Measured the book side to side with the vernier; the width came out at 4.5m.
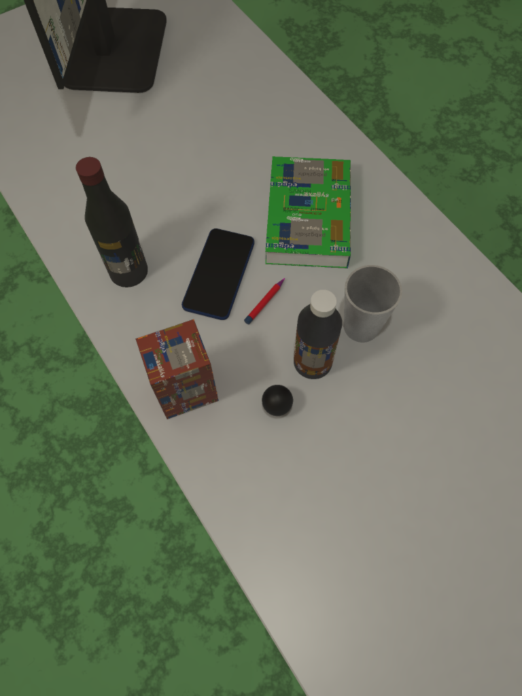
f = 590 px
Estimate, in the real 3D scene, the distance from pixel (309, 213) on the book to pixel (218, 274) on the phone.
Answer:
It's about 0.171m.
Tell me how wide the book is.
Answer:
Roughly 0.127m. The 4.5m figure must have the wrong number or unit.
